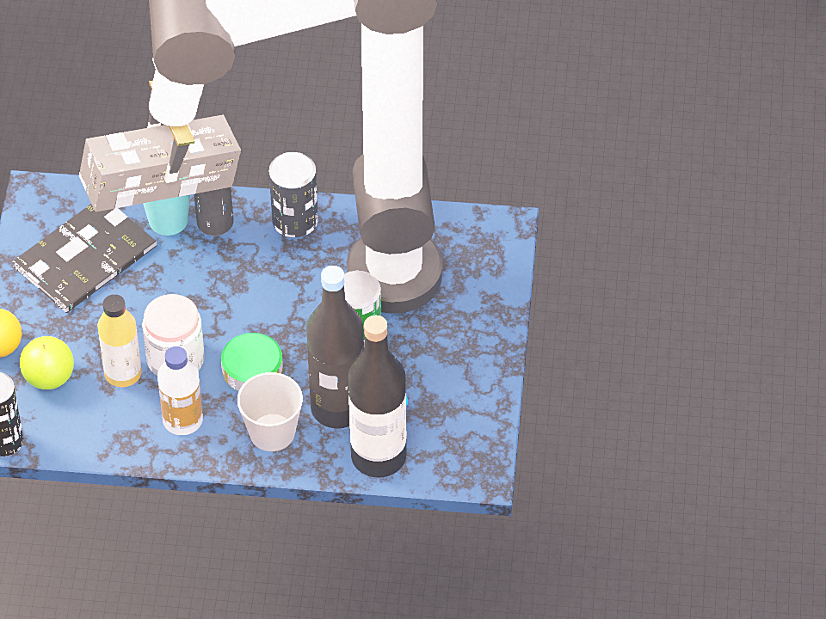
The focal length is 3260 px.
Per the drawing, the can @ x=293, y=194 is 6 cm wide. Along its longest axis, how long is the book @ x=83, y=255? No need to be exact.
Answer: About 16 cm.
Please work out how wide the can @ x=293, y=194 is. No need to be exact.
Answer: 6 cm.
